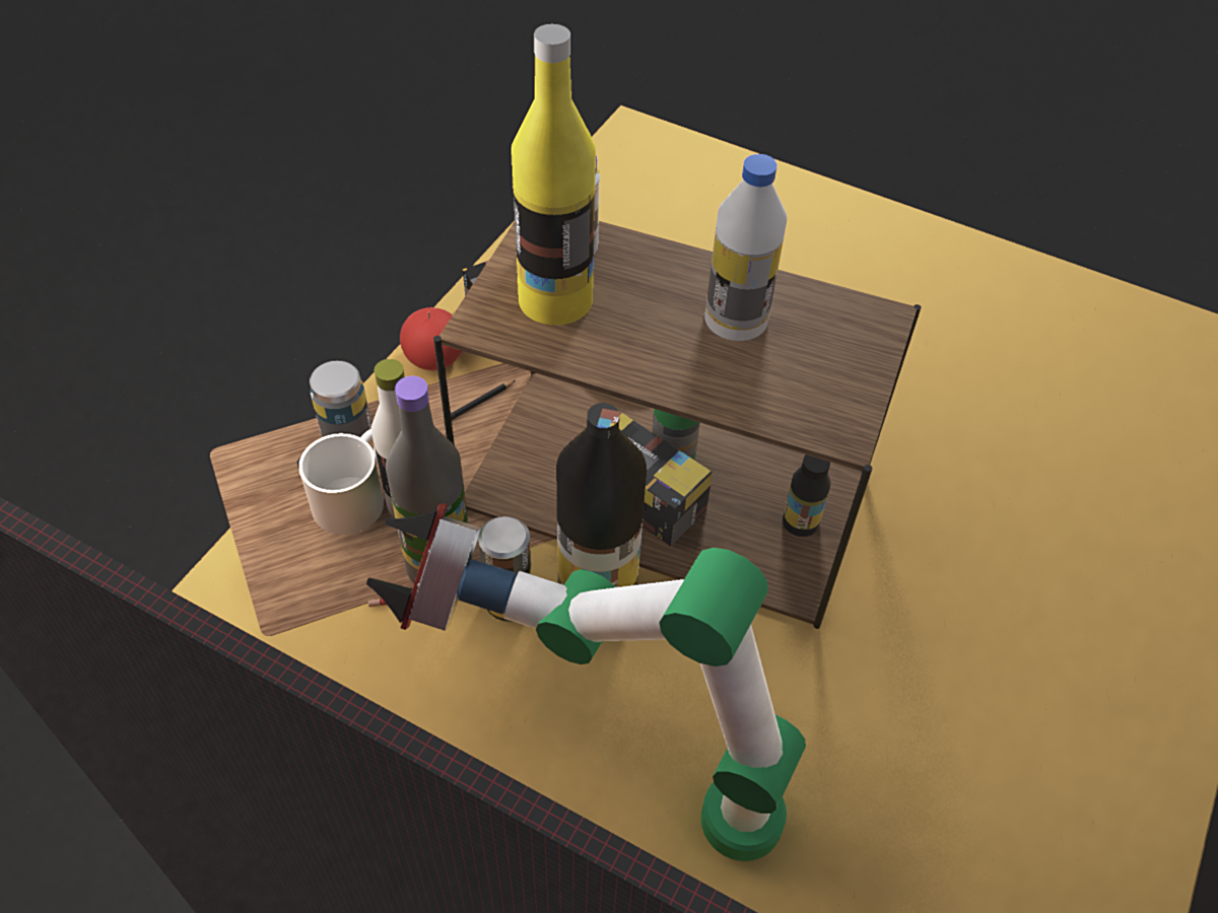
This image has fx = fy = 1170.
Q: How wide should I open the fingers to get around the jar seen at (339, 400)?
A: approx. 0.2 ft
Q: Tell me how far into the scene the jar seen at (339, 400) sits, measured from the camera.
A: approx. 4.5 ft
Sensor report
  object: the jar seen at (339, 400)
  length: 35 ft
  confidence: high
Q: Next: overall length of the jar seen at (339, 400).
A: It looks closer to 0.3 ft, so I'd double-check that 35 ft.
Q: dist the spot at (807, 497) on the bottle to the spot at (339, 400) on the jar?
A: approx. 1.8 ft
